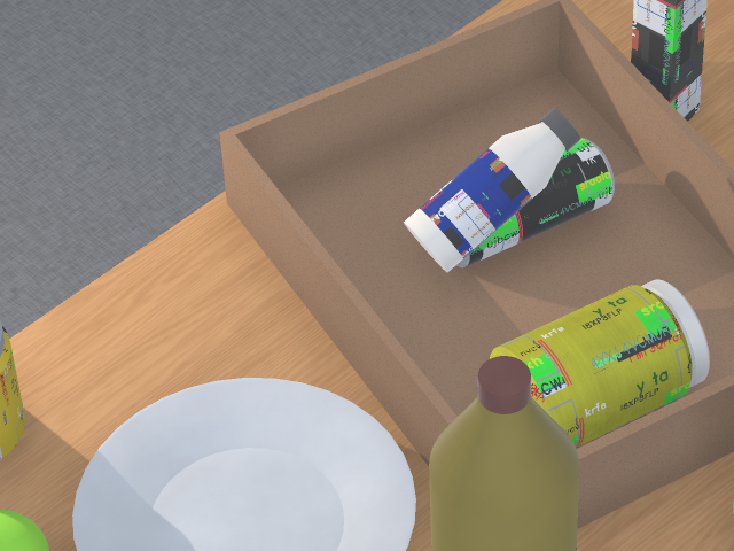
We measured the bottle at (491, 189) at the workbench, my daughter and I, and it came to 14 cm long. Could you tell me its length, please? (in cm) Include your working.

True size ≈ 14.0 cm (from the question)
There's nothing to calculate: the length is 14.0 cm.
